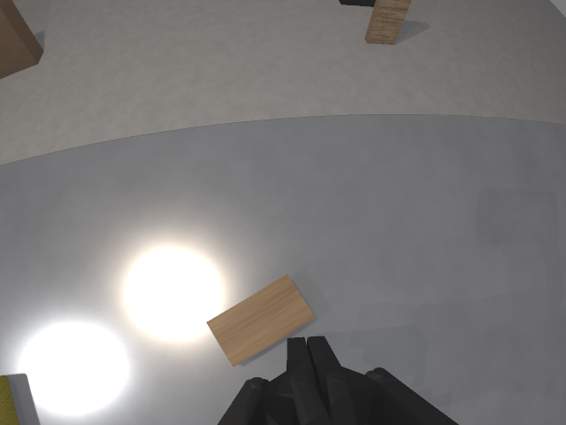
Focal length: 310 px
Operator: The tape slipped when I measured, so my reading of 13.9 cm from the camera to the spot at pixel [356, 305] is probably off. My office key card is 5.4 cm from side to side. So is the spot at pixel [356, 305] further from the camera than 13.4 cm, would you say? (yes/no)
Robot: yes
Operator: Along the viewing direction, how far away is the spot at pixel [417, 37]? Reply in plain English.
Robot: The camera is separated from the spot at pixel [417, 37] by 151.4 cm.
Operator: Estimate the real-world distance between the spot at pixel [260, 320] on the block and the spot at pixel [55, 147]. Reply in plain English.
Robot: Measured point to point, the spot at pixel [260, 320] on the block and the spot at pixel [55, 147] are 143 cm apart.
